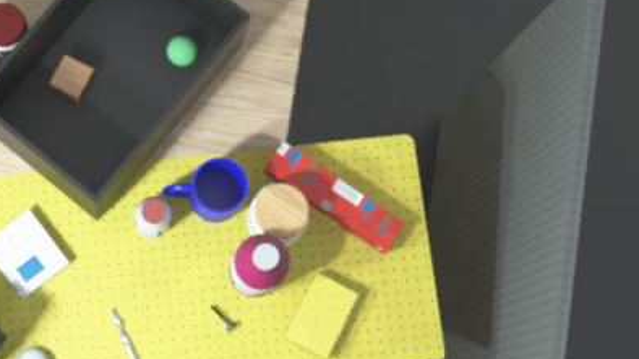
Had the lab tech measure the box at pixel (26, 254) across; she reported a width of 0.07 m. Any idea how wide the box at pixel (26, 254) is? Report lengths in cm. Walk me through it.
Actual size ≈ 7.0 cm, as given
No estimate is needed, so the answer is 7.0 cm.
